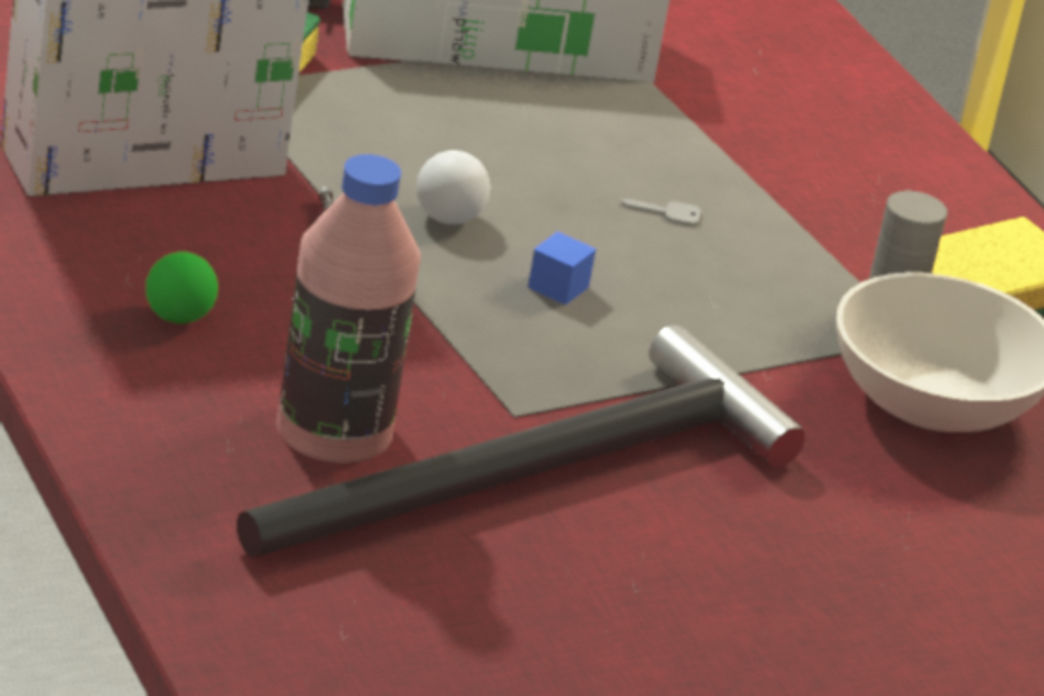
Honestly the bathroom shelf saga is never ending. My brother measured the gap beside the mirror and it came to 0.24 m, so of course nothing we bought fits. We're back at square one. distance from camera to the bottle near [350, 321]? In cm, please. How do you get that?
Physical span ≈ 6.2 cm
Endpoints: (294, 299), (410, 317)
Span in pixels = sqrt((410 - 294)^2 + (317 - 299)^2) = 117 px
Focal length ≈ 3640 px
Depth = focal length * physical span / span in pixels = 3640 * 6.2 / 117 = 192.9 cm
